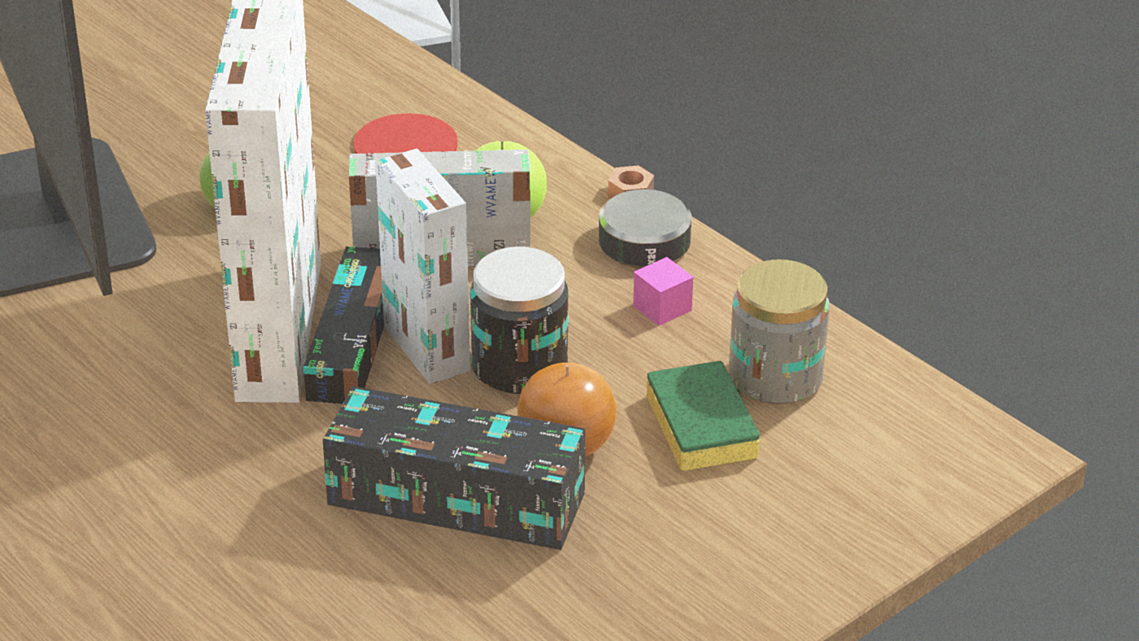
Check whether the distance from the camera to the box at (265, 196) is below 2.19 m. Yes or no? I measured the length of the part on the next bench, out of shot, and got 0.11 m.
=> yes
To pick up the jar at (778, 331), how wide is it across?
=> It measures about 0.08 m.
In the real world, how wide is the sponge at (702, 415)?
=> 0.07 m
